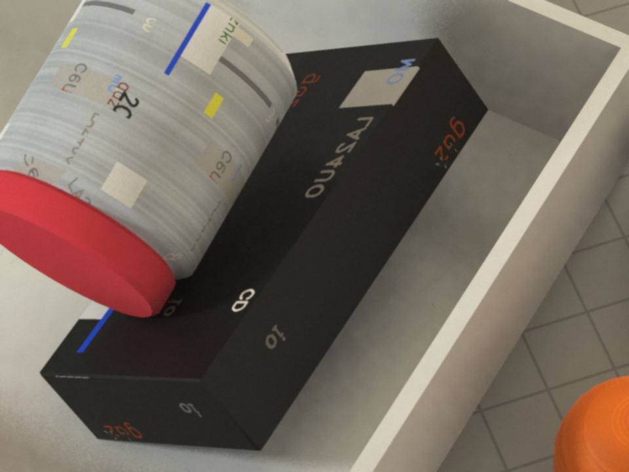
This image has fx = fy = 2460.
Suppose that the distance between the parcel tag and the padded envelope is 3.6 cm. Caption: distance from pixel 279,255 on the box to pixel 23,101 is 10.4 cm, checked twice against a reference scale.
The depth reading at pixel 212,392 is 82.9 cm.
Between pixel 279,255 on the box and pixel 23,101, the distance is 10.4 cm.
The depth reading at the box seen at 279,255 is 85.5 cm.
